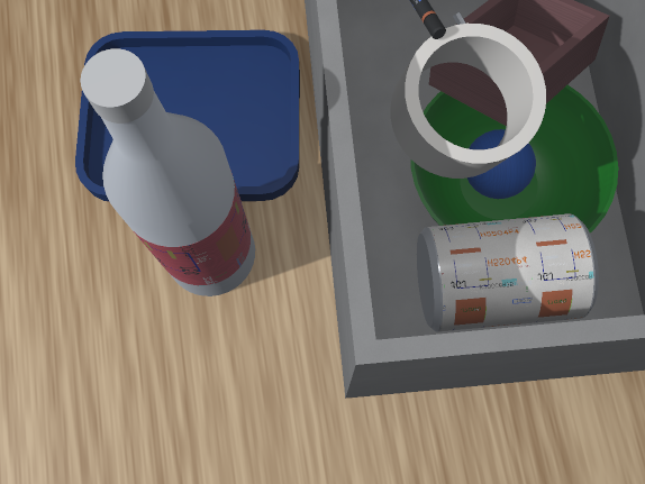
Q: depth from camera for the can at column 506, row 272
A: 19.3 in
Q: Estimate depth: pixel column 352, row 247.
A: 15.8 in
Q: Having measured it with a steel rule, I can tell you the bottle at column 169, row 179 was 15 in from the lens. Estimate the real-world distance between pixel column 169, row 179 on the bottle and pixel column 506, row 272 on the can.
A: 8.3 in
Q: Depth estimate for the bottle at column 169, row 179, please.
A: 15 in
